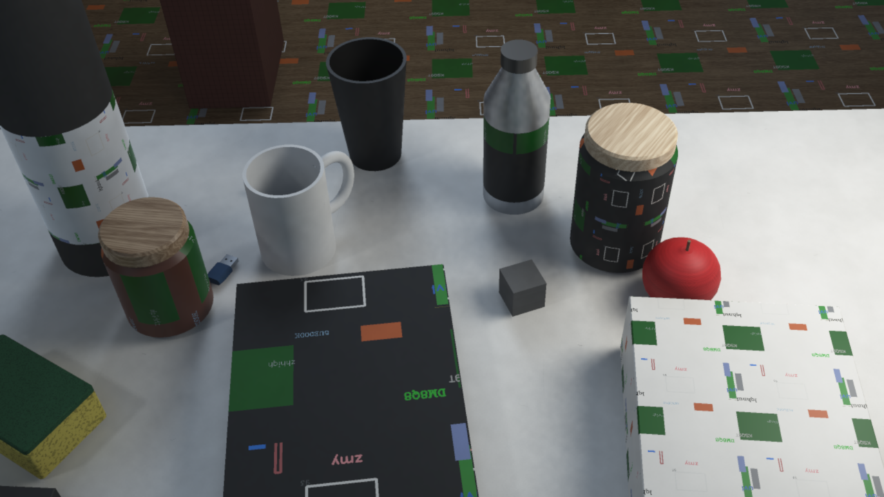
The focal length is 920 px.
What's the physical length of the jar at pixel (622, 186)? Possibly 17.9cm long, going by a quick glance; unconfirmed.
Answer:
14.2cm.
